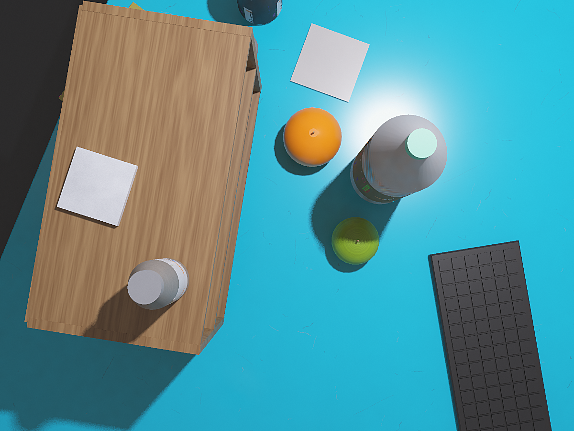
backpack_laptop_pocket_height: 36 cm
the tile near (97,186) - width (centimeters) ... 7
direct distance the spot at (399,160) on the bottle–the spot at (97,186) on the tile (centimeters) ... 32
